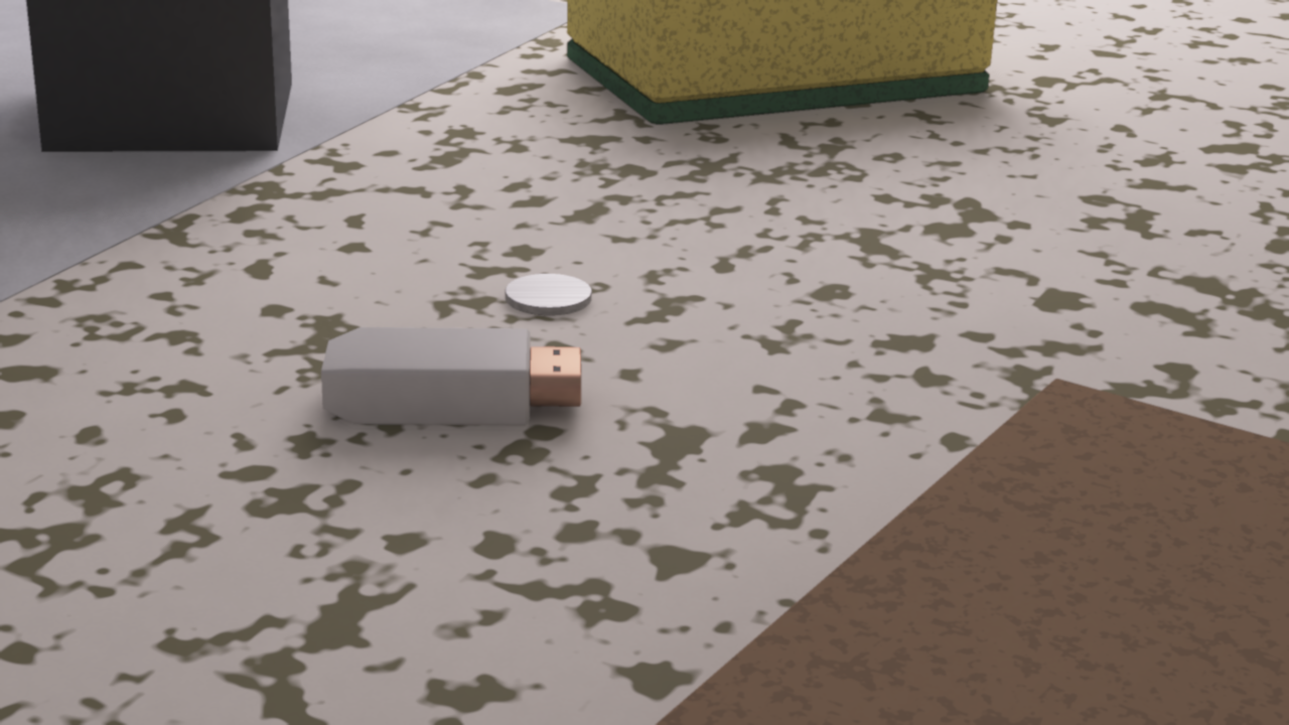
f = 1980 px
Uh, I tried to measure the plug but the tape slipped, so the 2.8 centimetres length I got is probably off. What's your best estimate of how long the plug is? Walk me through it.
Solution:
Depth ≈ 36.9 cm
Endpoints: (321, 376), (581, 376)
Size in the image = 581 - 321 = 260 px
Real size = depth × size in the image / focal length = 36.9 × 260 / 1980 = 4.8 cm
